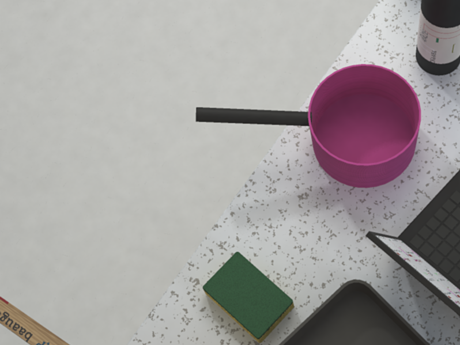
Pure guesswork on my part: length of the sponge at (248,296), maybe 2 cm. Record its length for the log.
12 cm

